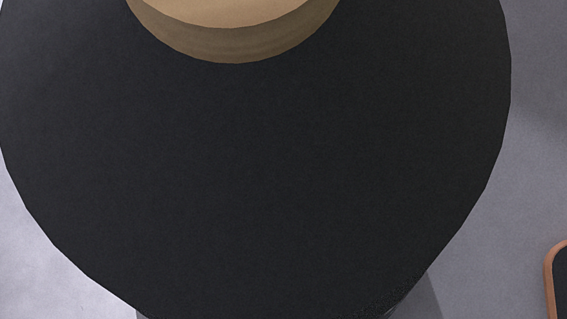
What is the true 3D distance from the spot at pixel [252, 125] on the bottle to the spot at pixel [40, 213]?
approximately 0.057 metres

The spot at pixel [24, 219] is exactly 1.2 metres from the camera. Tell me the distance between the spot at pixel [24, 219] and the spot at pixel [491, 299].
approximately 0.799 metres

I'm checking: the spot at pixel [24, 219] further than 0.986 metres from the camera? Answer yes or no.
yes

